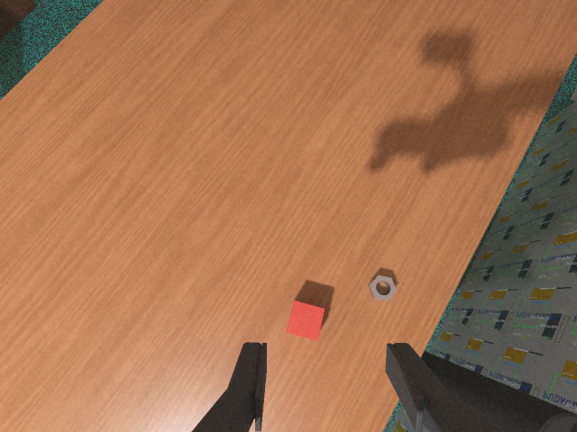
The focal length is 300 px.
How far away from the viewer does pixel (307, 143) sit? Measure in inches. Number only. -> 19.6
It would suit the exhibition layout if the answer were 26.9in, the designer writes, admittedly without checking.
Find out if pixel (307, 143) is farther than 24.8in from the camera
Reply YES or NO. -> NO.
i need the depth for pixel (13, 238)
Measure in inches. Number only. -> 18.4
